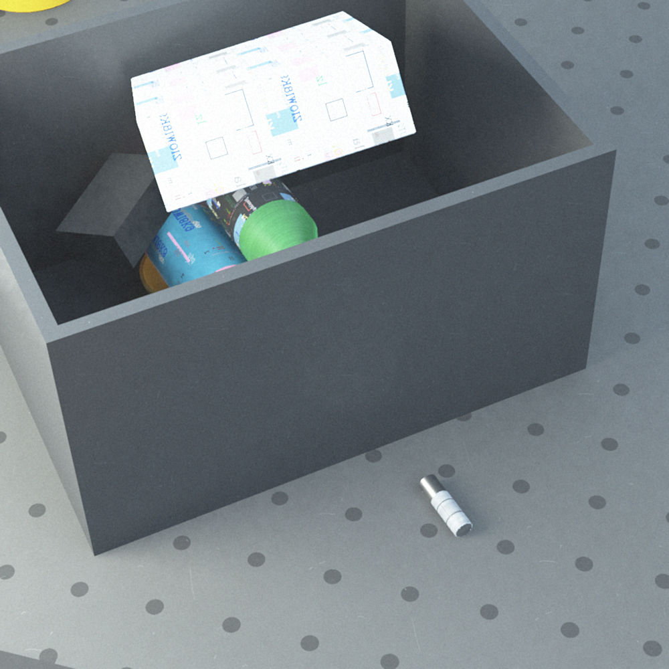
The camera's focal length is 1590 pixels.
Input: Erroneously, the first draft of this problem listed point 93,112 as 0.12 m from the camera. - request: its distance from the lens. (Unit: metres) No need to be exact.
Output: 1.22 m
